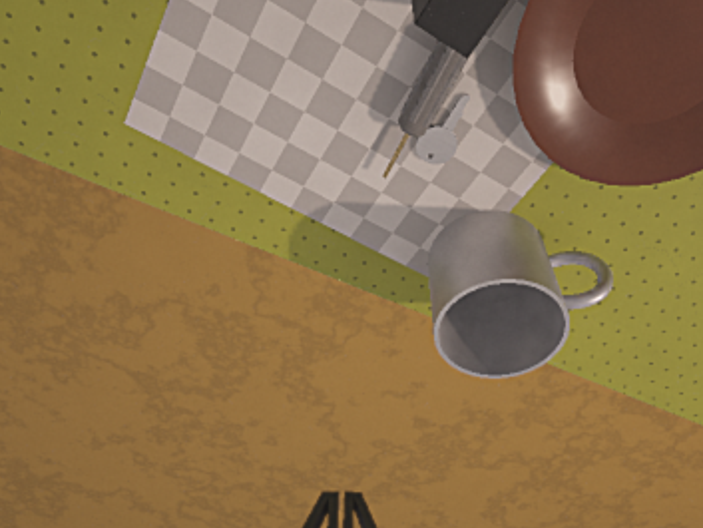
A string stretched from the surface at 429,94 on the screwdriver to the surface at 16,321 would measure 176.2 centimetres.
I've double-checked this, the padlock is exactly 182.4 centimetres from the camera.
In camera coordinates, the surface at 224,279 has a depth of 165.5 centimetres.
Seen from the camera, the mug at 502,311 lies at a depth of 47.8 centimetres.
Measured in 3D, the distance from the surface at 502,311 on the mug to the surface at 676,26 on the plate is 22.7 centimetres.
